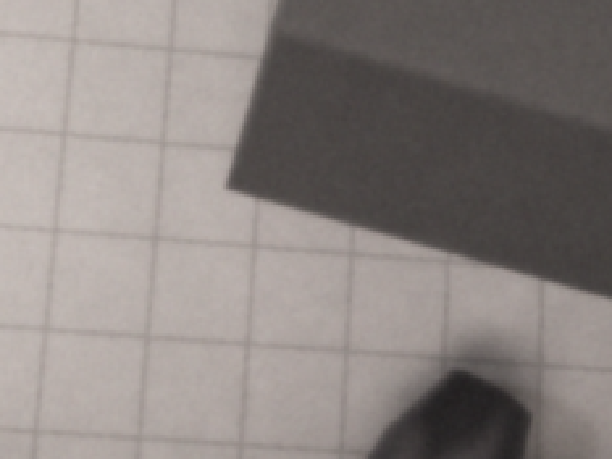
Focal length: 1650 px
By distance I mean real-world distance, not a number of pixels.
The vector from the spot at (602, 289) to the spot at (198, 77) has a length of 3.9 cm.
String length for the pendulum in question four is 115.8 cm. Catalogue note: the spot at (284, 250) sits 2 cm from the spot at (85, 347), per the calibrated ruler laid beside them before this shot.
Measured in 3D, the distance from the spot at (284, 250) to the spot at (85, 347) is 2 cm.
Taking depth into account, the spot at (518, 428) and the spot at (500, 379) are 1.2 cm apart.
